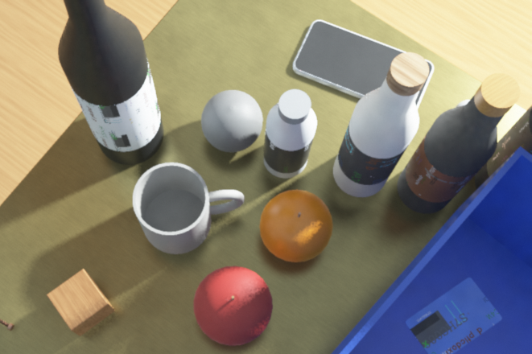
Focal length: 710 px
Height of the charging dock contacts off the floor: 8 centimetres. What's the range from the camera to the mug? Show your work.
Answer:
Physical span ≈ 8.9 cm
Endpoints: (149, 169), (208, 230)
Span in the image = √((208 − 149)² + (230 − 169)²) = 85 px
Distance from the camera = focal length × physical span ÷ span in the image = 710 × 8.9 ÷ 85 = 74.3 cm
